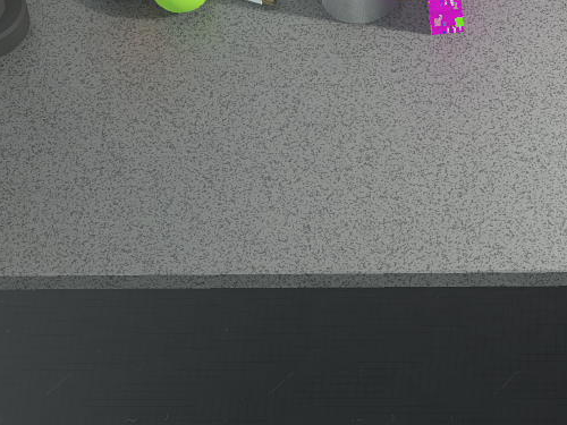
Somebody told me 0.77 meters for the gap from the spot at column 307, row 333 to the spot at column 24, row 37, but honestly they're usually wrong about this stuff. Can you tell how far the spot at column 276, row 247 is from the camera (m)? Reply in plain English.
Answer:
It's about 2.97 meters away.
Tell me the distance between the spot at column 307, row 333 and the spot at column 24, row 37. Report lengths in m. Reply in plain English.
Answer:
Just about 0.9 meters.
